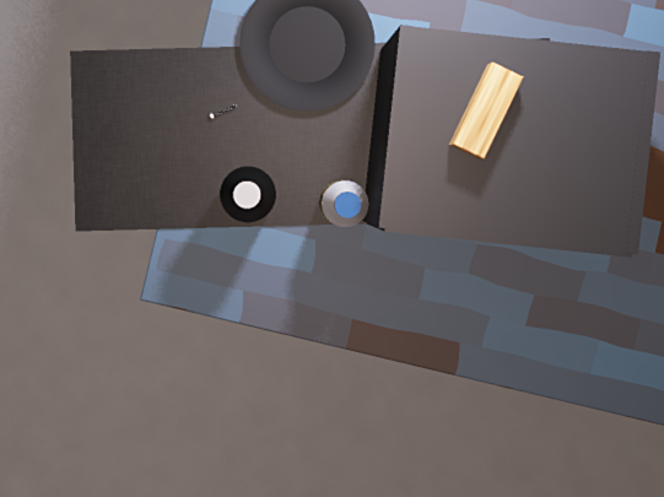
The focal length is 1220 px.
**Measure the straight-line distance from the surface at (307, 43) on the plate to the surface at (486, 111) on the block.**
0.34 m

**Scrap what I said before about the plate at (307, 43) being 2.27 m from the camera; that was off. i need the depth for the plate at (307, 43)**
1.53 m

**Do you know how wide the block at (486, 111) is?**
0.04 m

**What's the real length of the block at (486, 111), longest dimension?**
0.1 m

